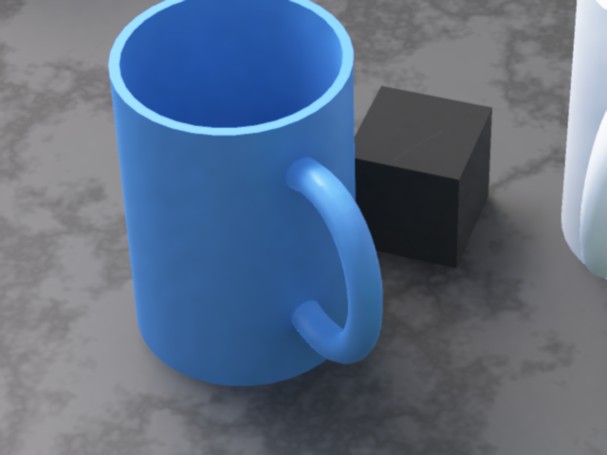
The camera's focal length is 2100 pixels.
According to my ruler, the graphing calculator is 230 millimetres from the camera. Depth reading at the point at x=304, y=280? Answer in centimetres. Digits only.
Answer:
61.9
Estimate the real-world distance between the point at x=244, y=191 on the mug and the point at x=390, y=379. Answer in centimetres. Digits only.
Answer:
8.9
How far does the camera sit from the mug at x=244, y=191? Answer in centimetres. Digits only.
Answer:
58.9
